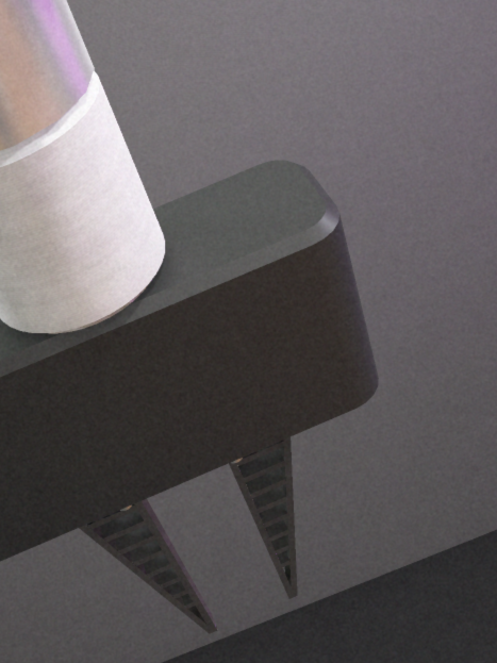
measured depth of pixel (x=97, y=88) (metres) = 0.191
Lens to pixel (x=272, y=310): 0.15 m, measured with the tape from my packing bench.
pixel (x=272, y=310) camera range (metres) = 0.15
